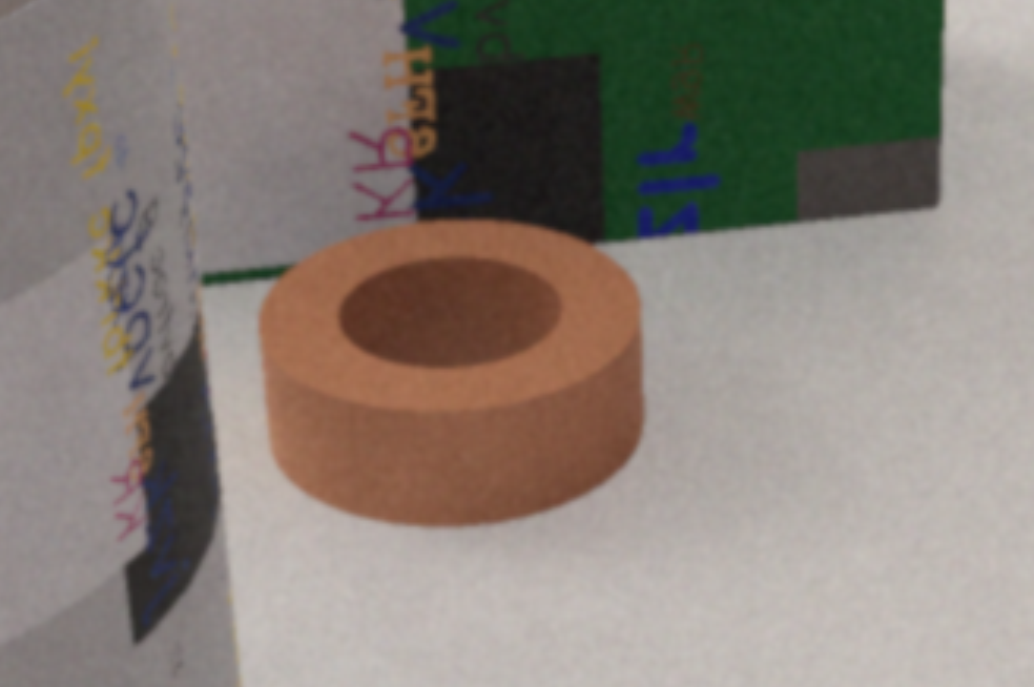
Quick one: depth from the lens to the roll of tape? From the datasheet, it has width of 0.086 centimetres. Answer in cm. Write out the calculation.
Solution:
0.086 centimetres can't be right, so I'll go by the picture.
Real size ≈ 5.3 cm
Edges: (263, 373), (641, 373)
Size in pixels = 641 - 263 = 378 px
Focal length ≈ 3510 px
Depth = focal length * real size / size in pixels = 3510 * 5.3 / 378 = 49.2 cm
